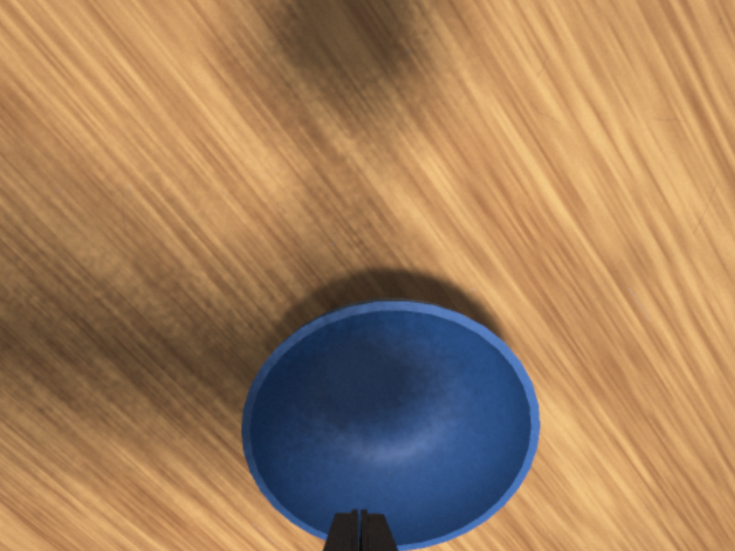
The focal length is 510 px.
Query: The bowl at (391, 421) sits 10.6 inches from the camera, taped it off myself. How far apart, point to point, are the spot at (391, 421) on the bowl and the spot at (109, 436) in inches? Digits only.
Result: 6.1
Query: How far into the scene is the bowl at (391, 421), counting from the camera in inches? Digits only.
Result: 10.6
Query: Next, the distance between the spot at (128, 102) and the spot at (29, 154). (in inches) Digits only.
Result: 2.1
